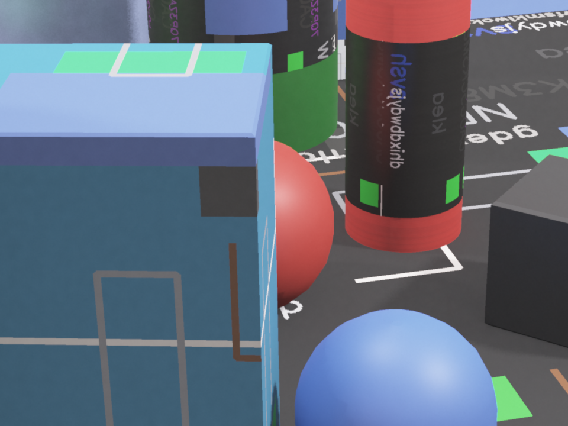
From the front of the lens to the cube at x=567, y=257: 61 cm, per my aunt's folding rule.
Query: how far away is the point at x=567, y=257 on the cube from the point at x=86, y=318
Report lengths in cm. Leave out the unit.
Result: 24.8
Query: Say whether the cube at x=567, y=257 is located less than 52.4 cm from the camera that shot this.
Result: Nope
